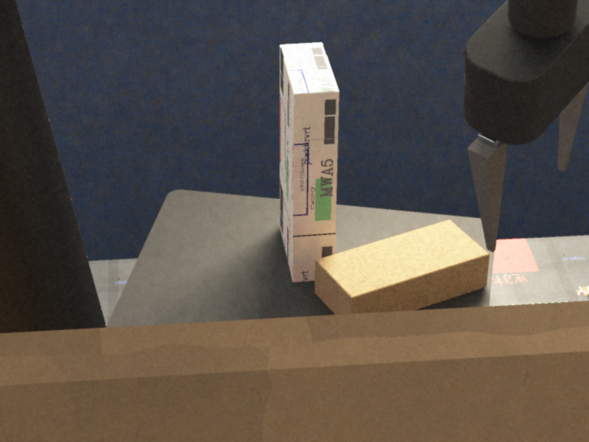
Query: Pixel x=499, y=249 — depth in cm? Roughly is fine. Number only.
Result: 127
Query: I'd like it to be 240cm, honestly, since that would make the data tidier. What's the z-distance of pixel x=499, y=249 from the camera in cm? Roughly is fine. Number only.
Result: 127
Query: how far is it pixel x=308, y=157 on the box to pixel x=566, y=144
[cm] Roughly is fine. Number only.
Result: 21
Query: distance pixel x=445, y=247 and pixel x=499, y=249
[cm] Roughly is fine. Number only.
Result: 8
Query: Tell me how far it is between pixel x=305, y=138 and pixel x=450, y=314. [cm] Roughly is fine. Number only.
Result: 79
